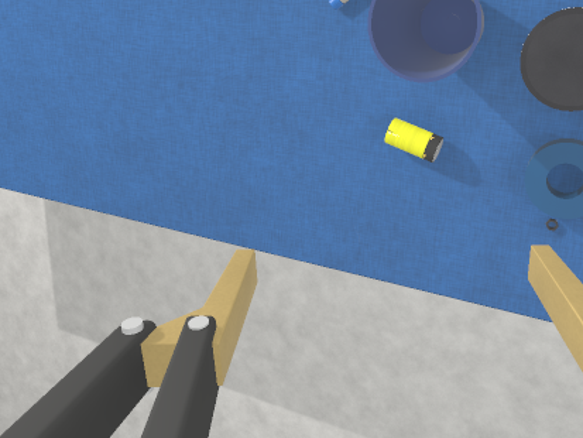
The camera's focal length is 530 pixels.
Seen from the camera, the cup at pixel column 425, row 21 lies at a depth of 0.452 meters.
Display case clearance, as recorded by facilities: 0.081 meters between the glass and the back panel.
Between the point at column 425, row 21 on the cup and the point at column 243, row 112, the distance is 0.225 meters.
